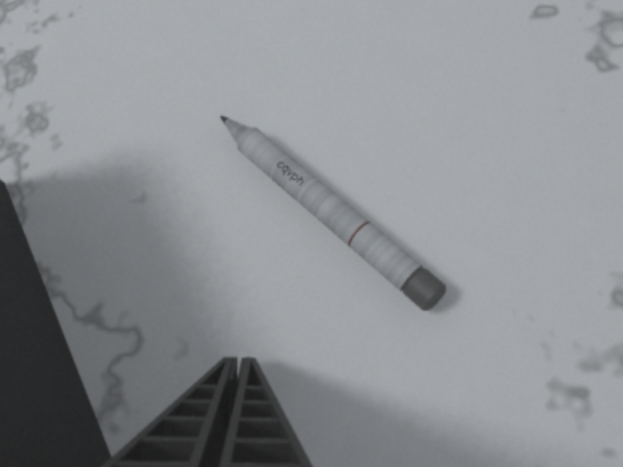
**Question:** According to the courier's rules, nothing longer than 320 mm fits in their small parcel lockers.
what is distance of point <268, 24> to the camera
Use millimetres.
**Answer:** The camera is 204 mm from point <268, 24>.

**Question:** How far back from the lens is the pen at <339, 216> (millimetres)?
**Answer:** It's about 164 mm away.

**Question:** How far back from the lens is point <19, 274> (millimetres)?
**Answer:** That's 166 mm.

